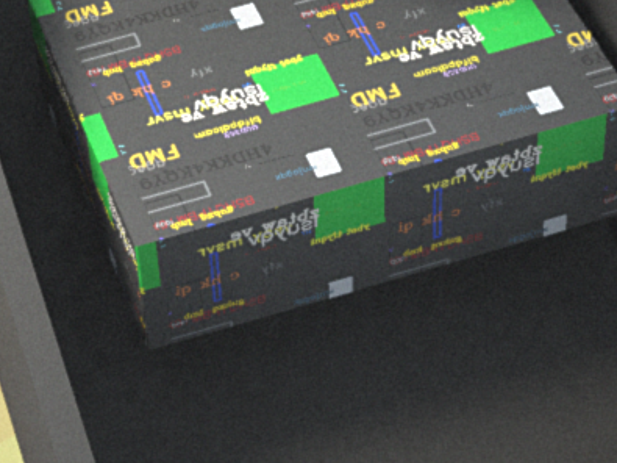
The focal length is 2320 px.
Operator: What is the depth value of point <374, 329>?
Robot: Around 104.5 centimetres.
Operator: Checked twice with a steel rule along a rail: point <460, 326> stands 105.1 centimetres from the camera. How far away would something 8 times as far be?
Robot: 840.8 centimetres.
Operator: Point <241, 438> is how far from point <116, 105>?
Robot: Around 16.2 centimetres.
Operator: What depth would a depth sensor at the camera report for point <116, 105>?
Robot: Around 96.6 centimetres.
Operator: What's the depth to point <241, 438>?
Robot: Around 102.2 centimetres.
